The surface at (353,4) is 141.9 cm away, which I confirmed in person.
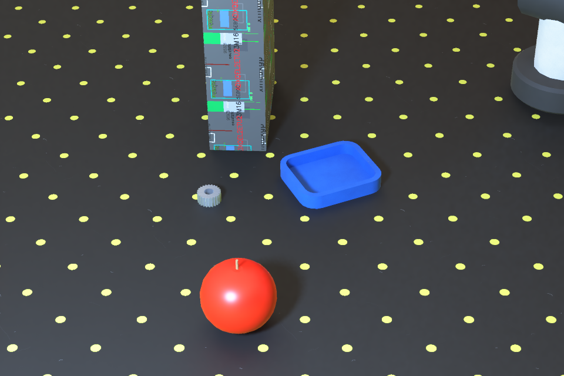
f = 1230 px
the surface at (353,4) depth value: 141.9 cm.
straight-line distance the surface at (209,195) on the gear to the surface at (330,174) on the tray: 11.8 cm.
